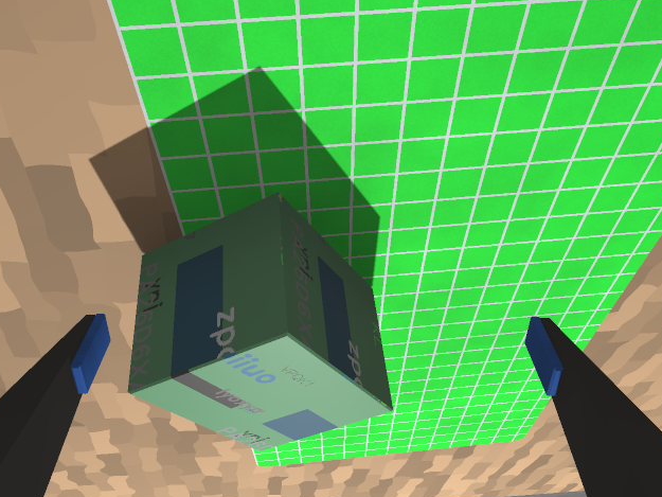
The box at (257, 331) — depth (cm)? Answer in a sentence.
The box at (257, 331) sits about 20.8 centimeters away.

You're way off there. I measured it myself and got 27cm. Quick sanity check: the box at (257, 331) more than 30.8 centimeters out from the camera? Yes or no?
No

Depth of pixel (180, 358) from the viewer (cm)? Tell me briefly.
28.5 centimeters.

